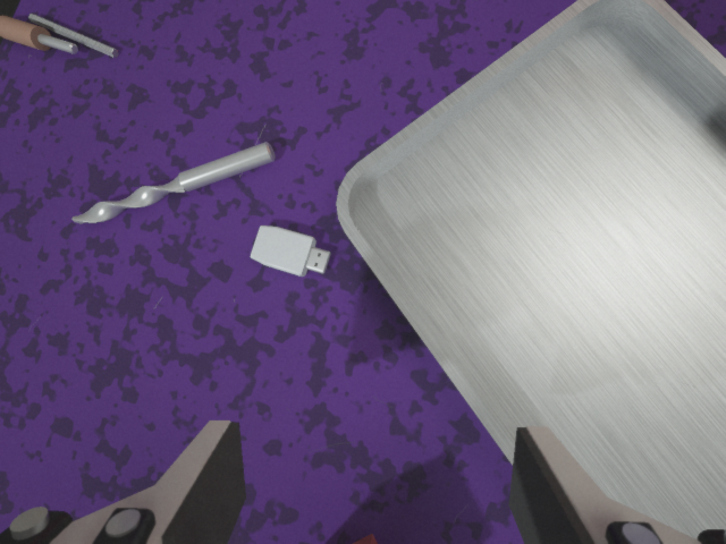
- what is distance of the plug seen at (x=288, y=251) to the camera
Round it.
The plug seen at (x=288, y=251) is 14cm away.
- 14cm
